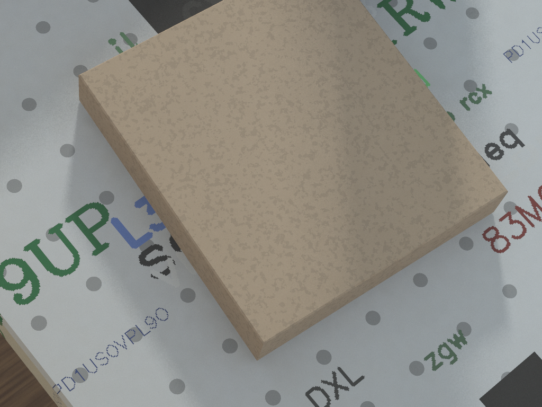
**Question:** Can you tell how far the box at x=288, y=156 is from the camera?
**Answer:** around 664 mm

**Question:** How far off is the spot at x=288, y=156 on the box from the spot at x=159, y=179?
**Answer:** around 67 mm

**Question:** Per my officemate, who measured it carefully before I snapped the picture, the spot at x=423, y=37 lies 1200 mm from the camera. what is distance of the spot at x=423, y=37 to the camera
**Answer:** 1200 mm

